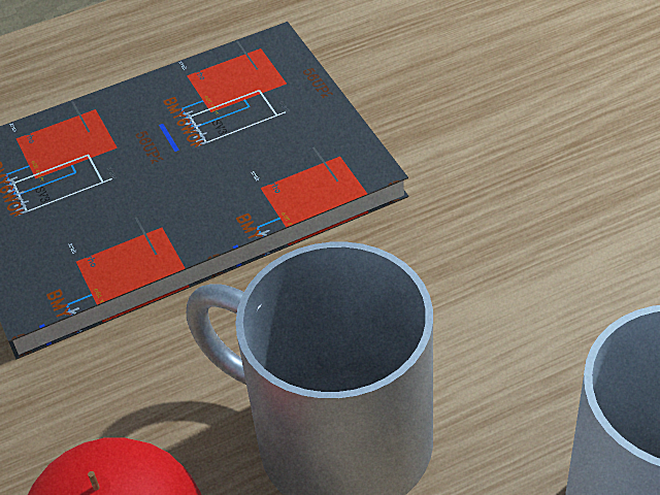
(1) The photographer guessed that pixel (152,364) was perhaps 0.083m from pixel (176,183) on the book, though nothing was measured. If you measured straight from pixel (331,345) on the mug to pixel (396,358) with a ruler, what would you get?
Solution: 0.031m
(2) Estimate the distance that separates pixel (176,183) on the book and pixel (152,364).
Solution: 0.108m
